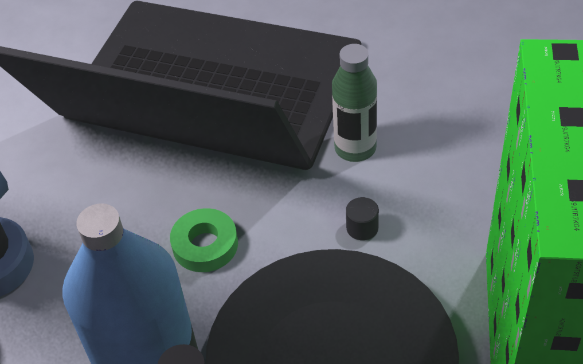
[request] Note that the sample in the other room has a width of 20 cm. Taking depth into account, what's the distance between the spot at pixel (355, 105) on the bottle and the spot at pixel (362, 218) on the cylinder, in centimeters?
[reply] 12 cm
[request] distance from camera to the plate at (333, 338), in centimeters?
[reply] 95 cm
